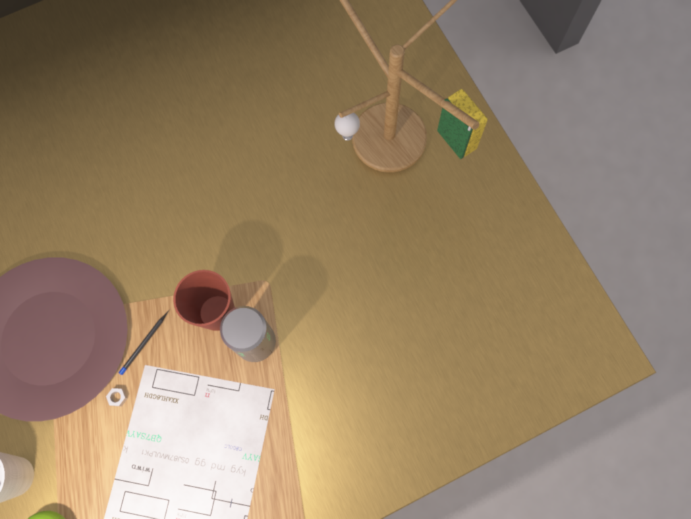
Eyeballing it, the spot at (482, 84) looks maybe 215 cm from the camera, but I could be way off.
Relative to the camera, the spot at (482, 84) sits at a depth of 196.9 cm.
